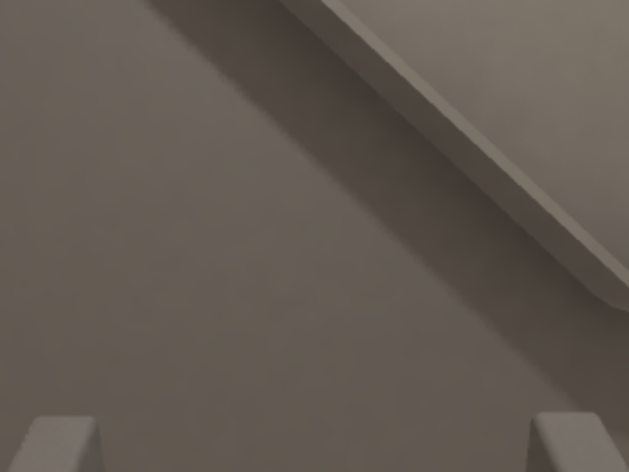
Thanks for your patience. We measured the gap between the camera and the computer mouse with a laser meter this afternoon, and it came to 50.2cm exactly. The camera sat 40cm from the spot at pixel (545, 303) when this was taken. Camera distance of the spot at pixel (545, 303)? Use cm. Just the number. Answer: 40
